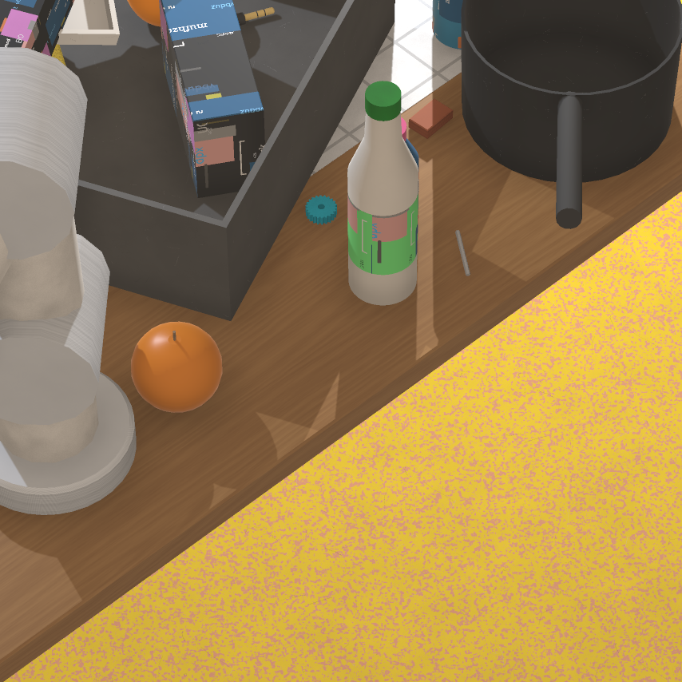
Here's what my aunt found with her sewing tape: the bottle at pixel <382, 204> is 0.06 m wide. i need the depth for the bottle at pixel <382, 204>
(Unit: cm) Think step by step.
Real size ≈ 6.0 cm (from the question)
Edges: (347, 192), (418, 192)
Apparent size = 418 - 347 = 71 px
Focal length ≈ 3260 px
Depth = focal length · real size / apparent size = 3260 · 6.0 / 71 = 275.5 cm
